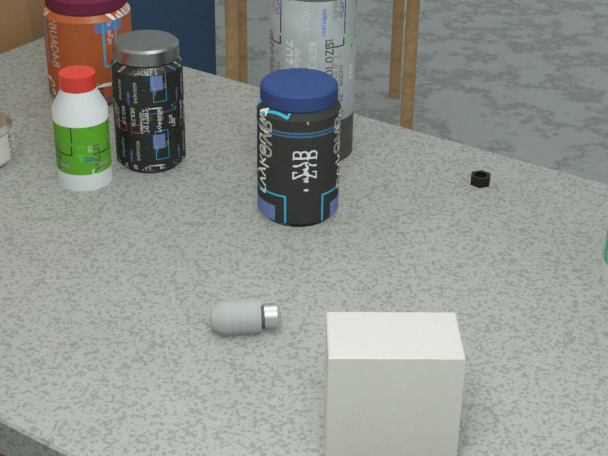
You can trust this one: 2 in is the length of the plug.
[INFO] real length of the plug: 2 in
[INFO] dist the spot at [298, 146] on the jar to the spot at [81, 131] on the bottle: 8 in
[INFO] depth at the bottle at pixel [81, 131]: 42 in
